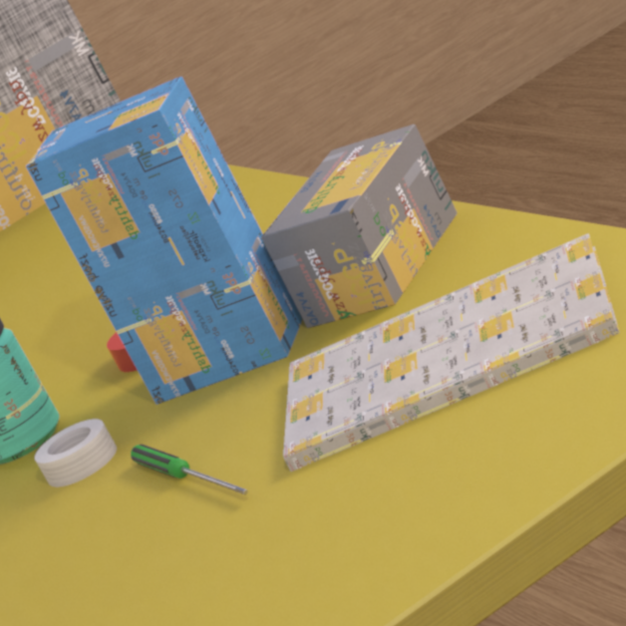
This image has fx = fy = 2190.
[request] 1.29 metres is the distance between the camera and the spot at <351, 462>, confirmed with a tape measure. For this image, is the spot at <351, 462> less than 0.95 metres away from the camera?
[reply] No
